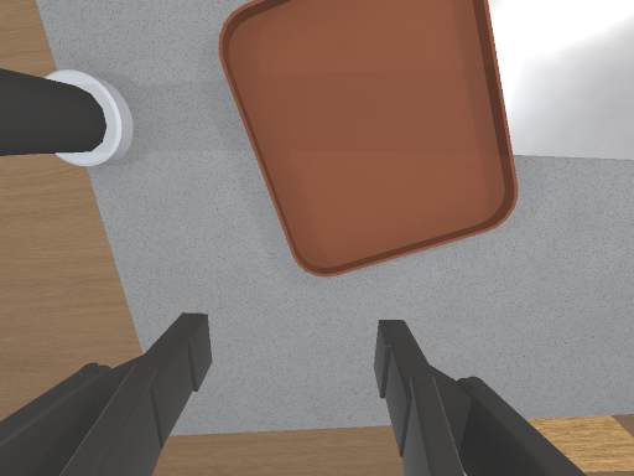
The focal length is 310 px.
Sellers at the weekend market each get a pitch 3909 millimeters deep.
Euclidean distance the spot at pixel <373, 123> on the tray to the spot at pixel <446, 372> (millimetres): 315
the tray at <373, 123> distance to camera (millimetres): 311
